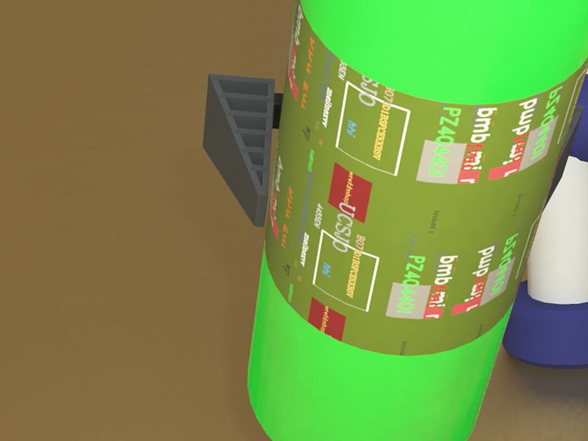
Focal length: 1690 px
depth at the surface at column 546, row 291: 0.963 metres
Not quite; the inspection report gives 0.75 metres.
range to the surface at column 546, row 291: 0.75 metres
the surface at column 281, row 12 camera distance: 1.844 metres
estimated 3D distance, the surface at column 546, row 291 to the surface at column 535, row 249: 0.019 metres
